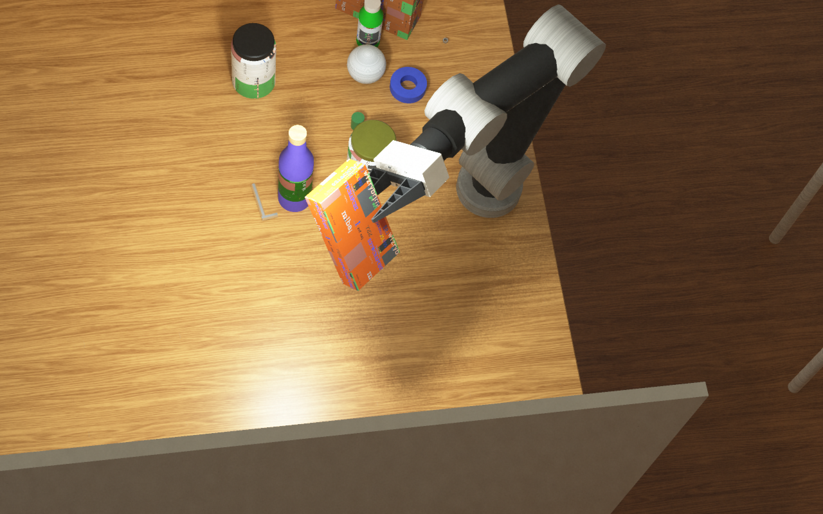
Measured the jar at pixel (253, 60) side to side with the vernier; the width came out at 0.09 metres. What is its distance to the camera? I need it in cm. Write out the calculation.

True size = 9.0 cm (as stated)
Opposite edges: (231, 61), (275, 61)
Size in pixels = 275 - 231 = 44 px
Focal length ~ 1440 px
Depth = focal length * true size / size in pixels = 1440 * 9.0 / 44 = 294.5 cm
